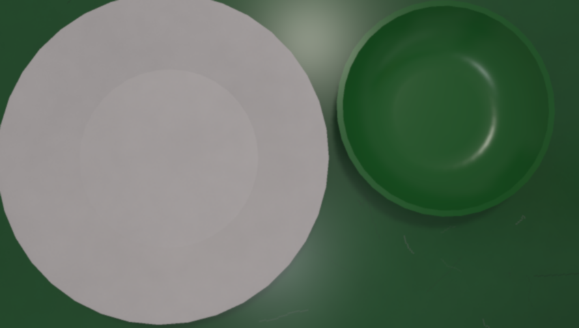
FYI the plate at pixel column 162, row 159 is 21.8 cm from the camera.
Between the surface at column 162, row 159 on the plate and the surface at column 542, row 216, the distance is 15.8 cm.
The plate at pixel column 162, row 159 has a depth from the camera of 21.8 cm.
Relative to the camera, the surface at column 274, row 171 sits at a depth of 21.4 cm.
